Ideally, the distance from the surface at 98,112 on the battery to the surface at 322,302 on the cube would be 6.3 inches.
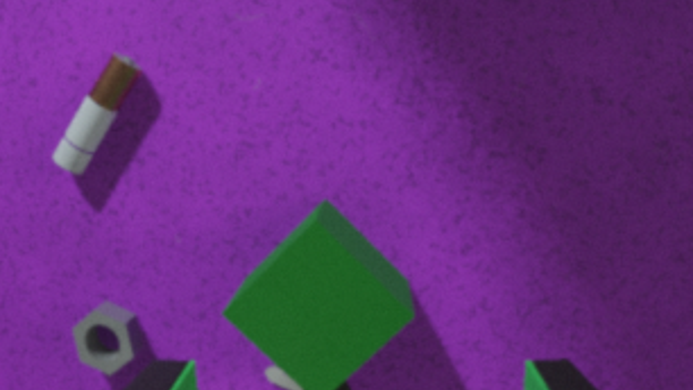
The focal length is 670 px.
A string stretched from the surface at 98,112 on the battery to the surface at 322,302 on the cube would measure 4.6 inches.
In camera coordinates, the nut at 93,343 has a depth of 10.8 inches.
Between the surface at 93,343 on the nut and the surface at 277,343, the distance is 3.9 inches.
